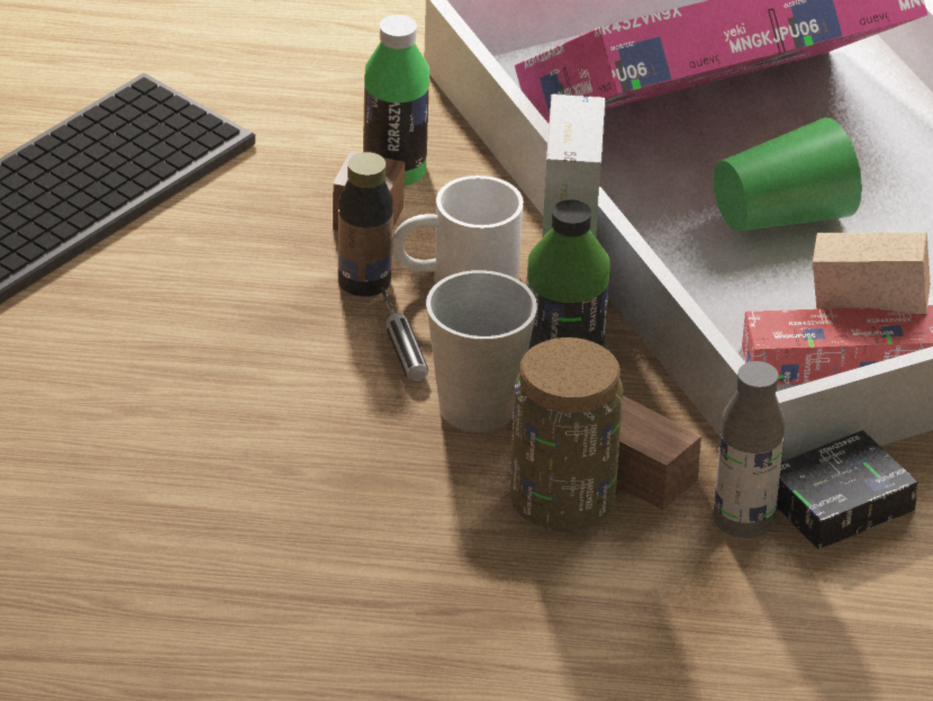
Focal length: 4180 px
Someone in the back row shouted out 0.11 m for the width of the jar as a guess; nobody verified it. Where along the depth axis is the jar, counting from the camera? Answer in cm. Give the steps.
True span ≈ 7.9 cm
Edge pixels: (513, 431), (619, 436)
Apparent span = √((619 - 513)² + (436 - 431)²) = 106 px
Depth = focal length · true span / apparent span = 4180 · 7.9 / 106 = 311.5 cm
